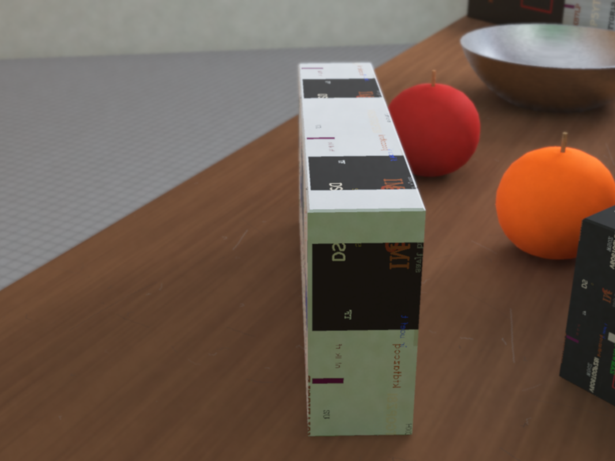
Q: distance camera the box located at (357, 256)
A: 29.1 cm
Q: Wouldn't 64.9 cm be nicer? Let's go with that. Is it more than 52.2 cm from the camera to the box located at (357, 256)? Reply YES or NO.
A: NO
